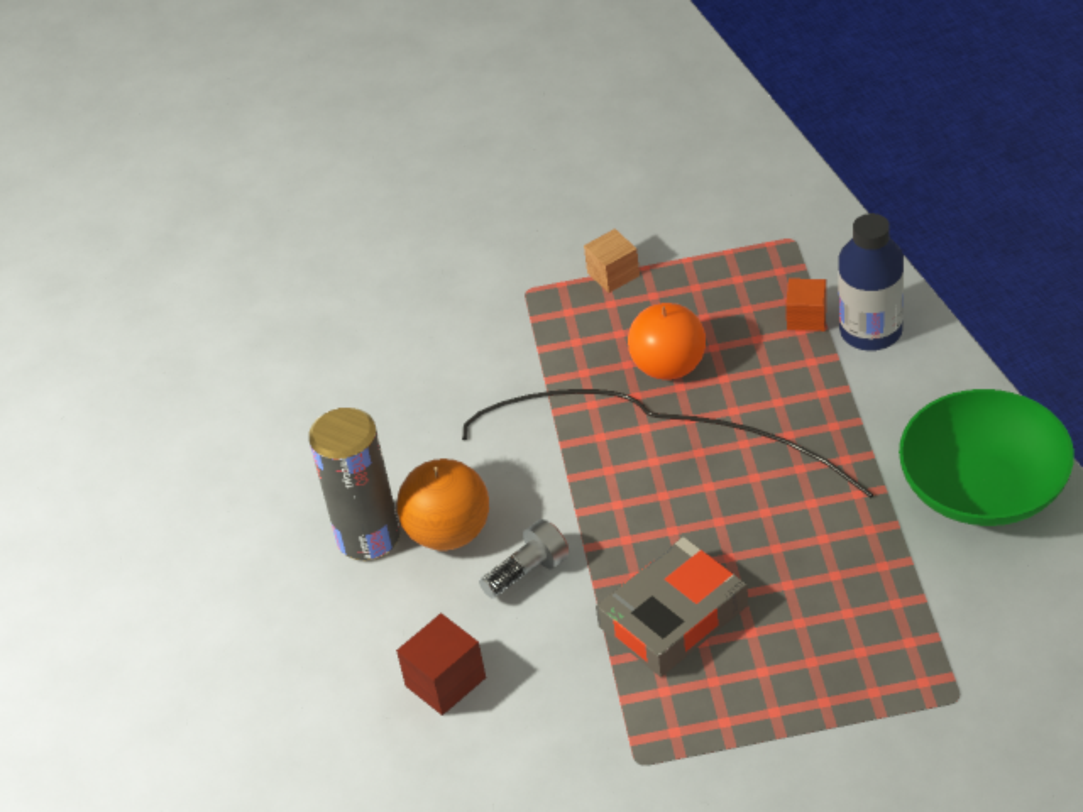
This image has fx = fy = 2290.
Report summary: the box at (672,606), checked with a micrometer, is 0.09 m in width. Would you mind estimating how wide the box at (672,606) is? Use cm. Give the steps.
Real span ≈ 9.0 cm (given)
There's nothing to calculate: the width is 9.0 cm.
